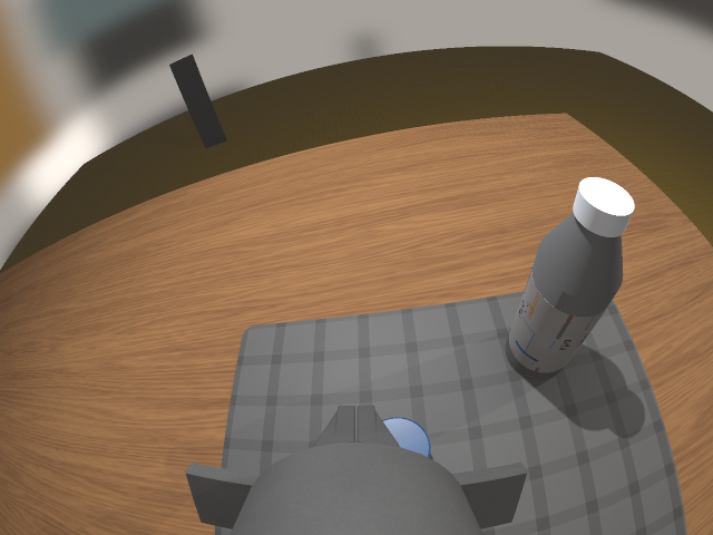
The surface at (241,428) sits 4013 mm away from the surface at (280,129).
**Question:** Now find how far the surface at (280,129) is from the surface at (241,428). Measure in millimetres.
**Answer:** 4013 mm

